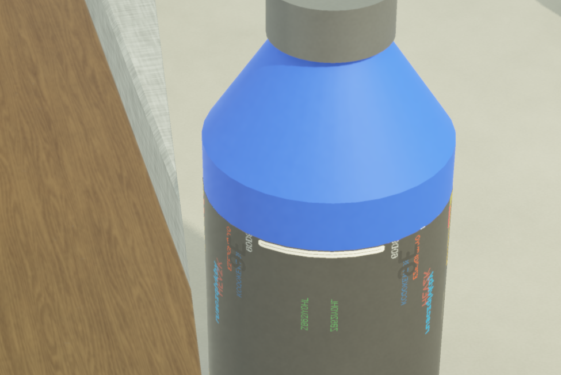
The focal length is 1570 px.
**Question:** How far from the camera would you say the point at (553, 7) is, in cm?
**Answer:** about 62.9 cm

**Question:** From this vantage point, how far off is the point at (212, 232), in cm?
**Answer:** about 37.9 cm

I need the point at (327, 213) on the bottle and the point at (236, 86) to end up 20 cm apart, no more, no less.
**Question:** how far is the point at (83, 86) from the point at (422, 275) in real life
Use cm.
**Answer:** about 208.1 cm

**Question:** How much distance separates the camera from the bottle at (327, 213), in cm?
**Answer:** about 35.3 cm

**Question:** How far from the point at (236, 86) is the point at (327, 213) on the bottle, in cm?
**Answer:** about 4 cm

